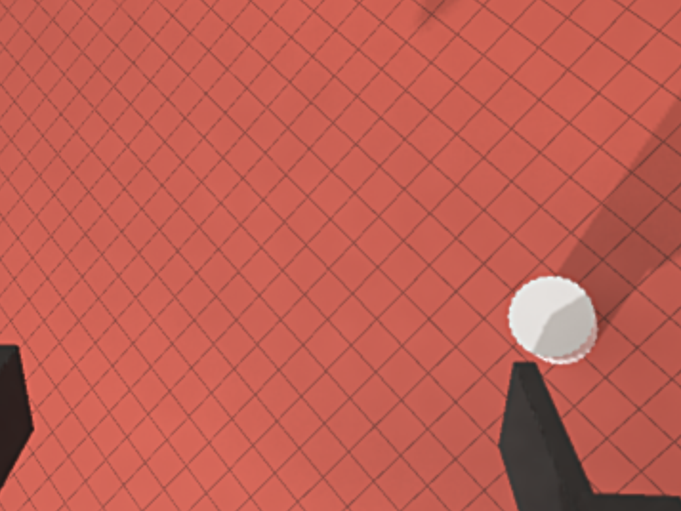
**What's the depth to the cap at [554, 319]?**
About 155 millimeters from the camera.

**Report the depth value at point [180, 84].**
Roughly 236 millimeters.

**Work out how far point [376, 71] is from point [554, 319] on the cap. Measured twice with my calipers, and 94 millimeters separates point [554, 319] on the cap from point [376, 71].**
I get 94 millimeters.

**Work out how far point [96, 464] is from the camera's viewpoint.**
222 millimeters from the camera.

